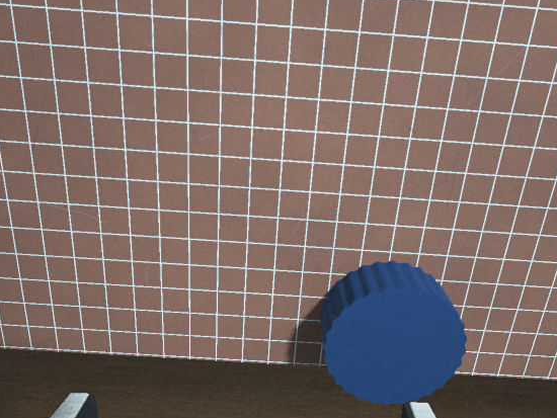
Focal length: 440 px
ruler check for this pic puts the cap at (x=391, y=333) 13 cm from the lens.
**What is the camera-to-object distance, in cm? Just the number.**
13

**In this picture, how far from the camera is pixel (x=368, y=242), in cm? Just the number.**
13.7

